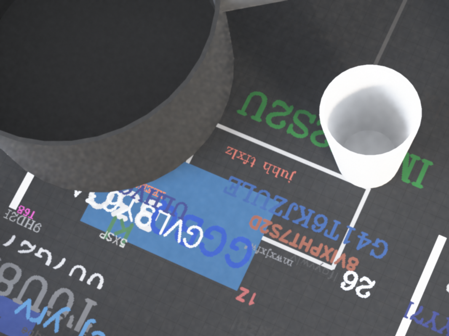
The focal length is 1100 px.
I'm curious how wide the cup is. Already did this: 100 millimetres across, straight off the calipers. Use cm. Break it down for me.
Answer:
True span = 10.0 cm (as stated)
There's nothing to calculate: the width is 10.0 cm.
